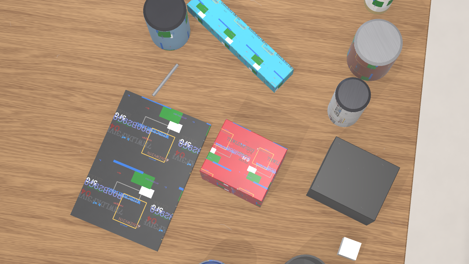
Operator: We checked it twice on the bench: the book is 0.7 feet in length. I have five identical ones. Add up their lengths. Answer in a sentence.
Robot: It works out to 3.5 feet.
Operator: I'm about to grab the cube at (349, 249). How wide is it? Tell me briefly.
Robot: 0.1 feet wide.
